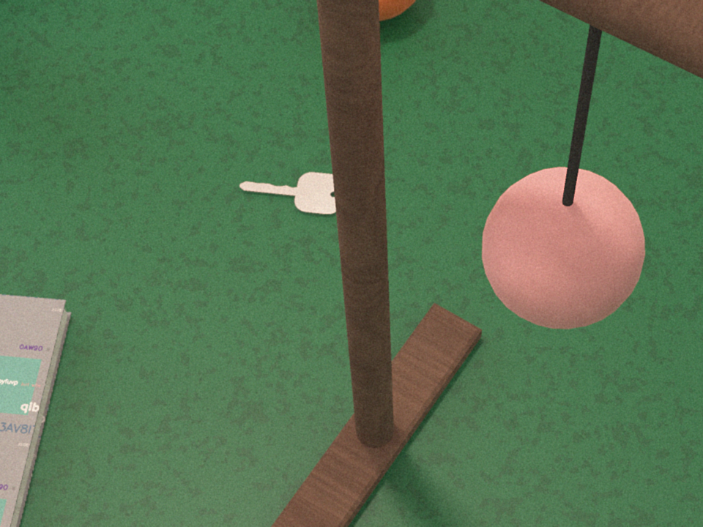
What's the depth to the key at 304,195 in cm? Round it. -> 84
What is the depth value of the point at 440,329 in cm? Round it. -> 78
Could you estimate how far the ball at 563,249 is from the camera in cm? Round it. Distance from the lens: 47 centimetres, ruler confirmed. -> 47
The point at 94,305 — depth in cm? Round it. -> 80
